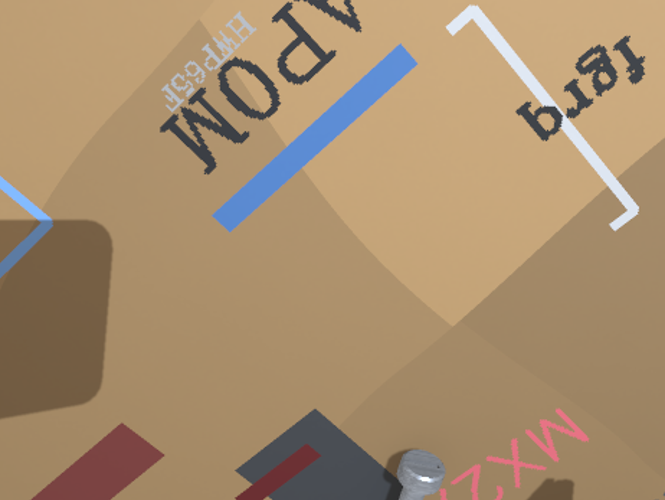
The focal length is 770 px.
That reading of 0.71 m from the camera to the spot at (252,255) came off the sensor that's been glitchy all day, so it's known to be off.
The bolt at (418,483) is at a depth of 0.123 m.
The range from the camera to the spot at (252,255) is 0.115 m.
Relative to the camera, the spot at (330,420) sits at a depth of 0.127 m.
